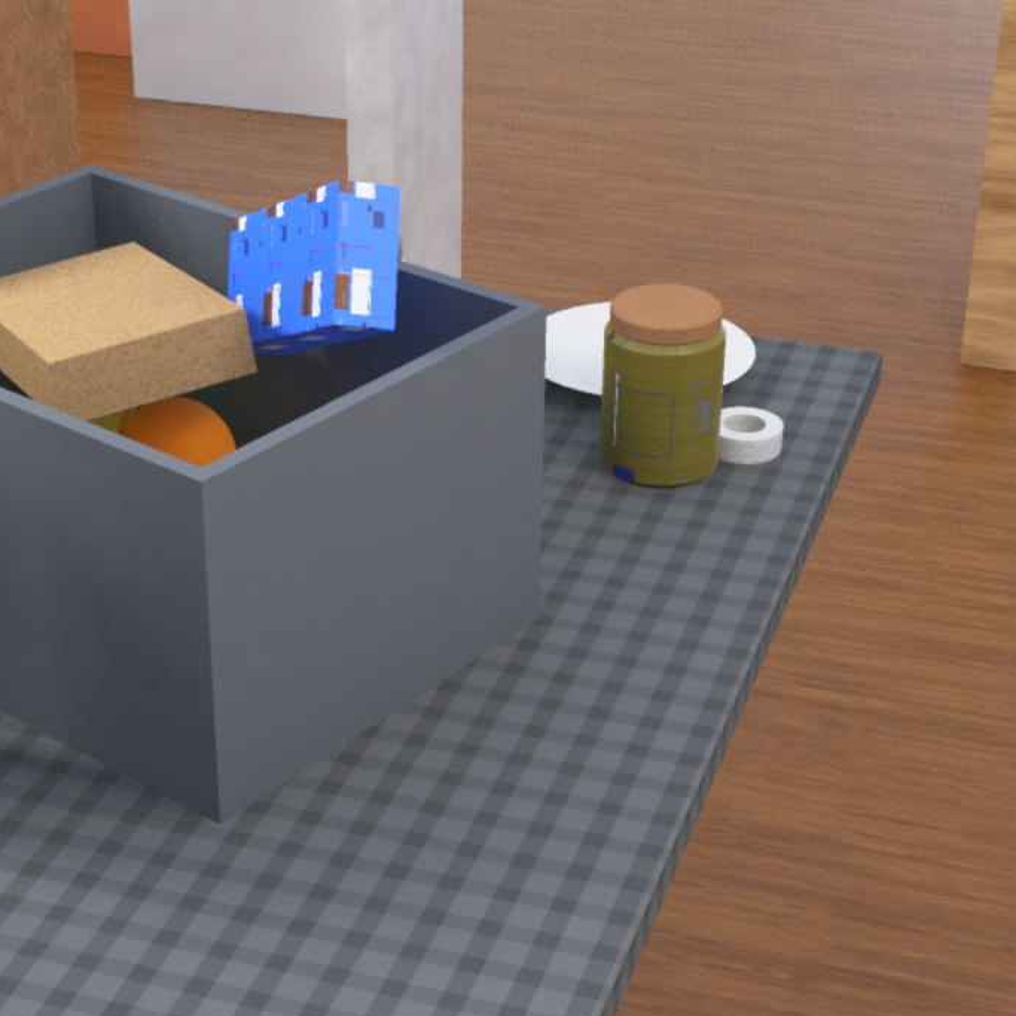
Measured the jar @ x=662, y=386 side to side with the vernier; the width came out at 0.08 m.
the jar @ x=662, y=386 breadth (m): 0.08
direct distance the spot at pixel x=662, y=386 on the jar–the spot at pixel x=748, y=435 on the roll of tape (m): 0.11
